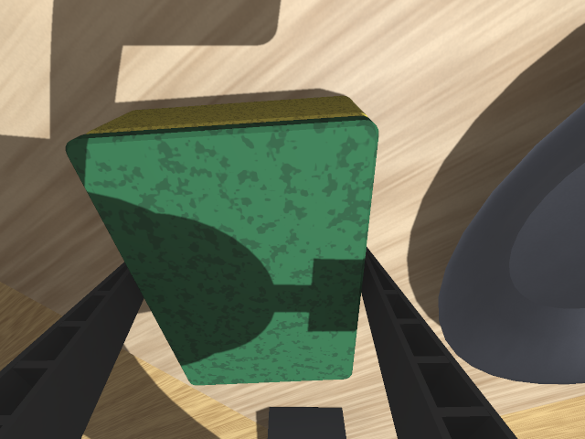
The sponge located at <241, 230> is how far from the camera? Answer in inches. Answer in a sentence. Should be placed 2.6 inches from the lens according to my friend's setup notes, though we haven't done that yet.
Relative to the camera, the sponge located at <241, 230> sits at a depth of 3 inches.
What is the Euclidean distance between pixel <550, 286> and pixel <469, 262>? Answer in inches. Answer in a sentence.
The straight-line distance between pixel <550, 286> and pixel <469, 262> is 2.6 inches.
